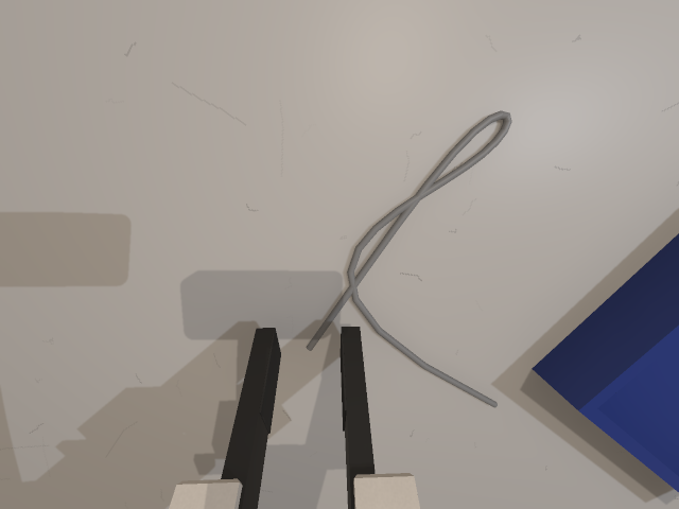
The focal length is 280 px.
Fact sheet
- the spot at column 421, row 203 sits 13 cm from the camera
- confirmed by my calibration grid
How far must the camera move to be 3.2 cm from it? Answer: 9.8 cm
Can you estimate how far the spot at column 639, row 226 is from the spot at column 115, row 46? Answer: 25.1 cm
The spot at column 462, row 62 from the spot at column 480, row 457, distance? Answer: 21.9 cm
